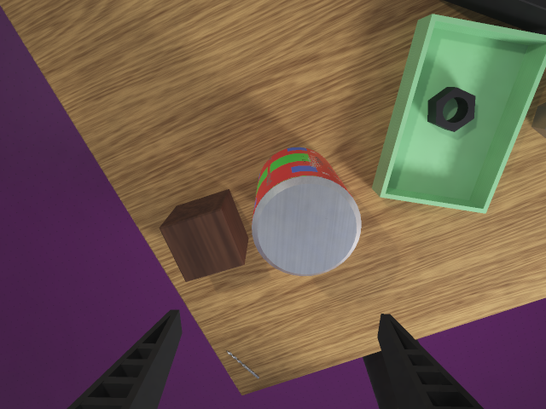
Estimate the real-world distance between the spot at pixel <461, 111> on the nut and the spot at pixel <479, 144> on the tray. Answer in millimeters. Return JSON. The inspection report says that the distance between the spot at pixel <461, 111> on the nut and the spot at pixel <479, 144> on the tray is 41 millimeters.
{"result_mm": 41}
